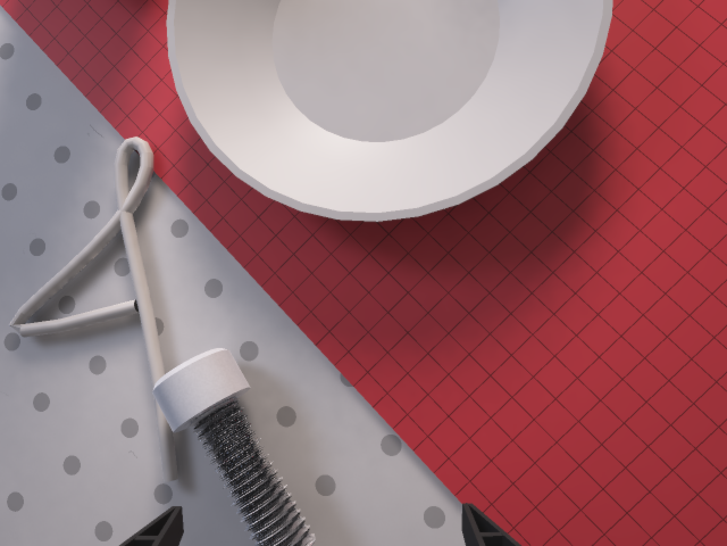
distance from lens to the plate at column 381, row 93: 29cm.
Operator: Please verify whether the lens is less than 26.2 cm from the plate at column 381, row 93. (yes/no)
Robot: no
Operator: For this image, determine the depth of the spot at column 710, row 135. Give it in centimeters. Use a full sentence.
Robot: Relative to the camera, the spot at column 710, row 135 sits at a depth of 26.9 cm.
